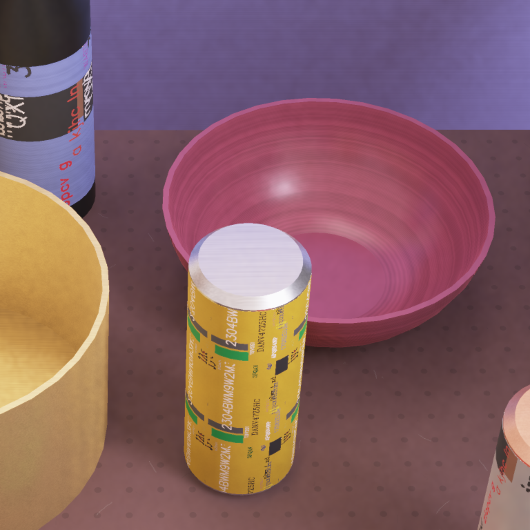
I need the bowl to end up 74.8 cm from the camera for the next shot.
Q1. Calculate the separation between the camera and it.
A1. 93.1 cm

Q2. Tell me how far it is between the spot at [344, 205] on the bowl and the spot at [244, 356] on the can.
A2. 22.5 cm

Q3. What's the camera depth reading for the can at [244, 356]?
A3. 72.8 cm

